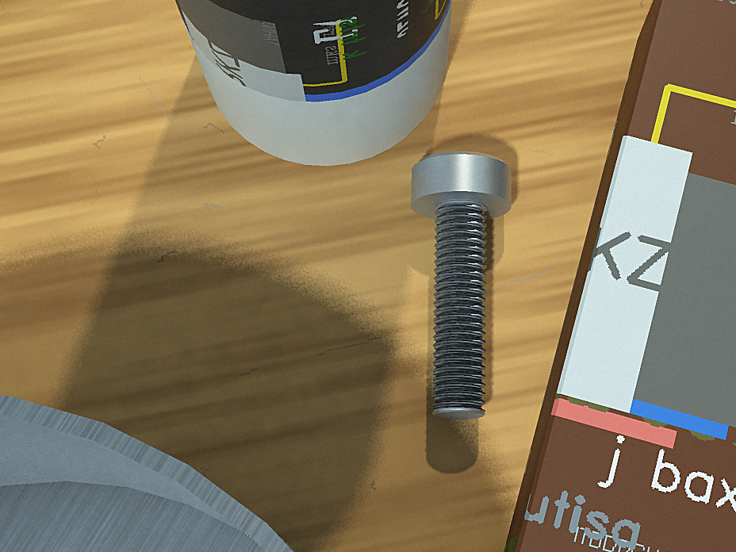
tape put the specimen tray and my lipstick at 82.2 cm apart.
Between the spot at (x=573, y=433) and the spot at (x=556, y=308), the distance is 5.1 cm.
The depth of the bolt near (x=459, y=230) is 28.3 cm.
